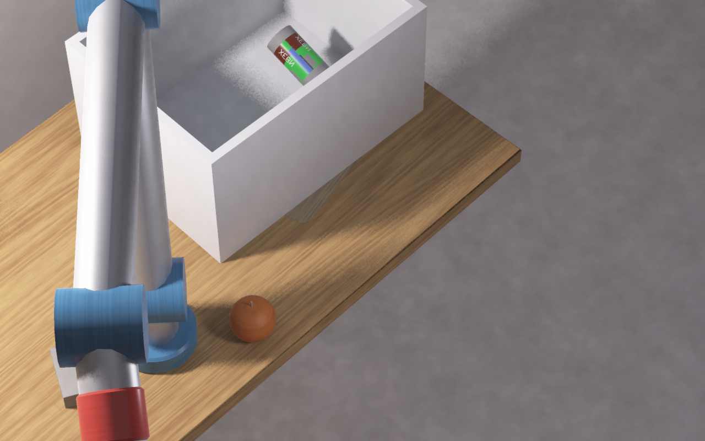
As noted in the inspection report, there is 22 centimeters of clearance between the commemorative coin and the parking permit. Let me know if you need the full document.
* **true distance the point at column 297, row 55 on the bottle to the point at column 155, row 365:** 52 centimeters
